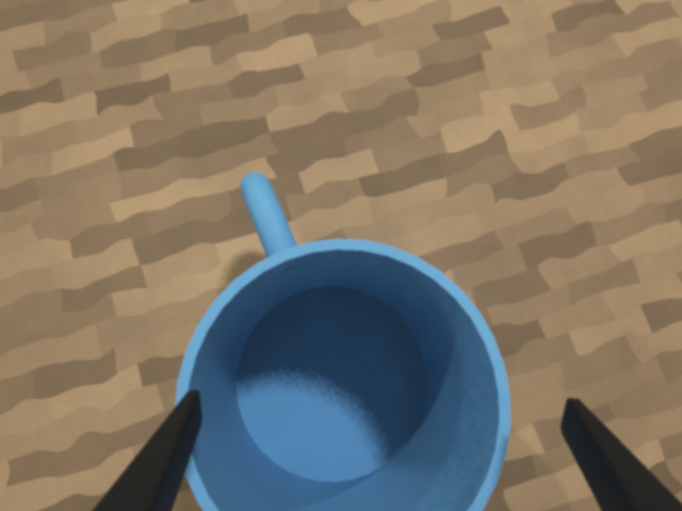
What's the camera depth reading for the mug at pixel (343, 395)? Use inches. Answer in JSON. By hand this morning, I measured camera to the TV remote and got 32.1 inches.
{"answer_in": 9}

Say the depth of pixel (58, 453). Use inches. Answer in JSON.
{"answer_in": 8.7}

